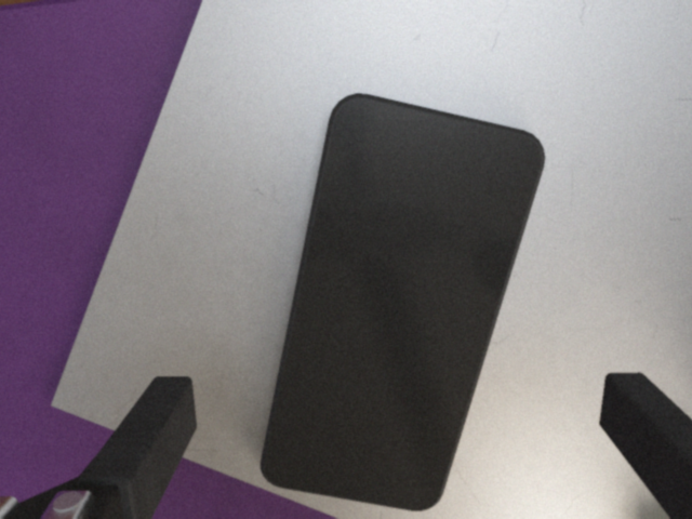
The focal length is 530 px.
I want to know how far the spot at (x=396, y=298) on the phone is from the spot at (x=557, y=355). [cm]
about 6.9 cm
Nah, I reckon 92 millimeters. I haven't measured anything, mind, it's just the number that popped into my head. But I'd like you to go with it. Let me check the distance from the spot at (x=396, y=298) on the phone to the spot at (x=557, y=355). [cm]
about 6.9 cm
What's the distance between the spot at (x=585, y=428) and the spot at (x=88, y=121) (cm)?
about 21.9 cm
